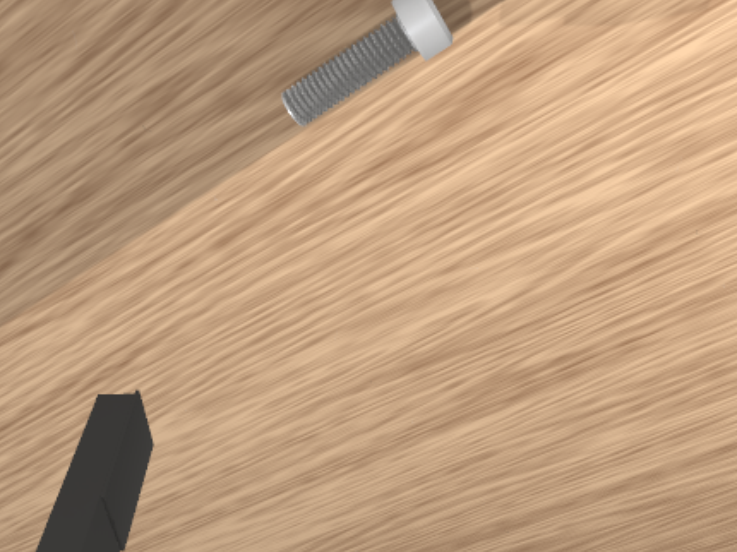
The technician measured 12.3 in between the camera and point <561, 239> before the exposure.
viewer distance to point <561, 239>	12.3 in.
